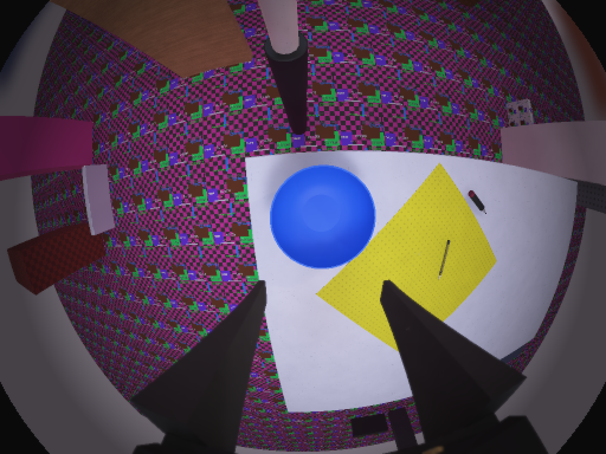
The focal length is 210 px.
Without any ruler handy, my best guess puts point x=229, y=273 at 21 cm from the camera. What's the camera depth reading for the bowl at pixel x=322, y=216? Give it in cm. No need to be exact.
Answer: 42 cm.
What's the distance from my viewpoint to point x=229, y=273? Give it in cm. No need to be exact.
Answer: It's about 138 cm away.
